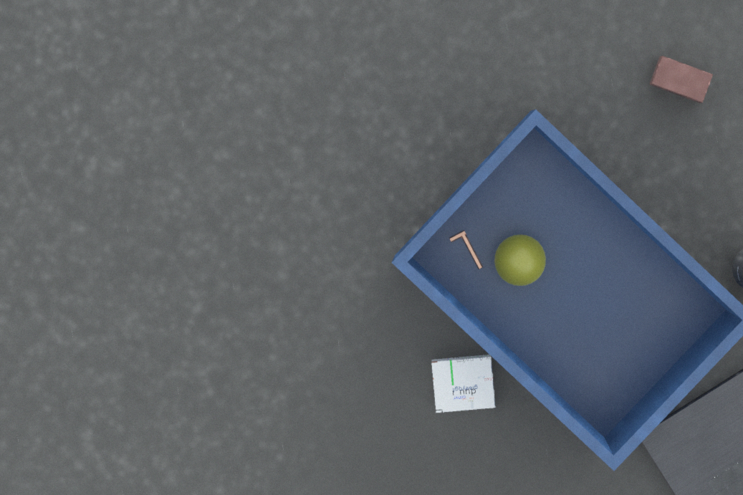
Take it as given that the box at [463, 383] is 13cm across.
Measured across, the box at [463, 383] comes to 13cm.
